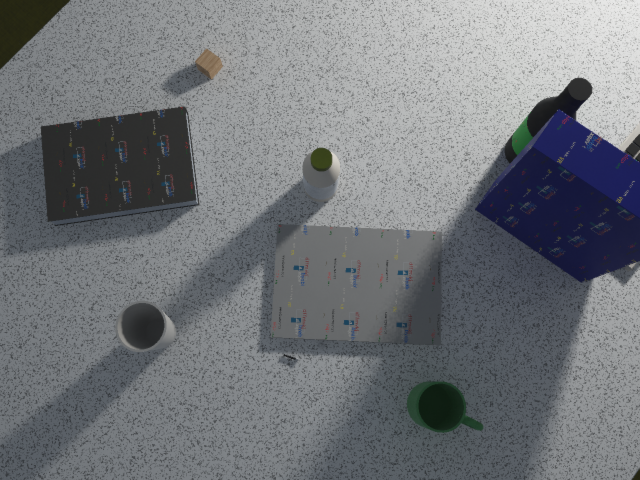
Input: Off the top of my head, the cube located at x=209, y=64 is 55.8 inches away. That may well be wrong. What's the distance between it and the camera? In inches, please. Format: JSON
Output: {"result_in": 41.6}
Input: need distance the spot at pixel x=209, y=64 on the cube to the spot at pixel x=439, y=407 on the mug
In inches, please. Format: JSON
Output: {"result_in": 24.4}
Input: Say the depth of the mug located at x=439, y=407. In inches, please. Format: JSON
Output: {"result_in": 38.5}
